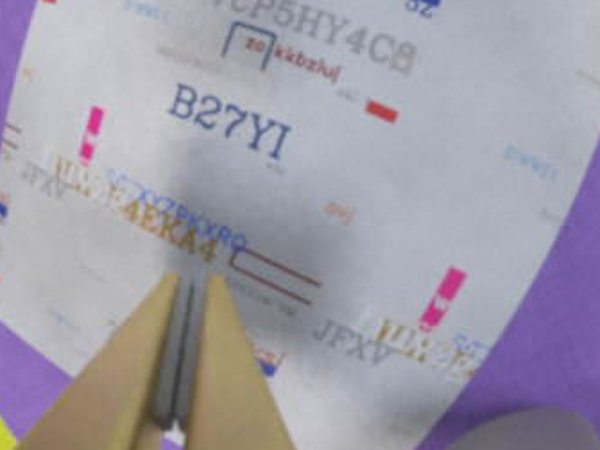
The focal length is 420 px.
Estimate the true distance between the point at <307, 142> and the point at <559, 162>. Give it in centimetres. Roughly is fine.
8 cm.
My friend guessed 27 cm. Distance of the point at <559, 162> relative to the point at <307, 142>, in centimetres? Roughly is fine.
8 cm.
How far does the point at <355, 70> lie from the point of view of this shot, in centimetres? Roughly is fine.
12 cm.
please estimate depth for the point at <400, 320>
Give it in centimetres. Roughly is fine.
14 cm.
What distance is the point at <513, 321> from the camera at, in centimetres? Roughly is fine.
13 cm.
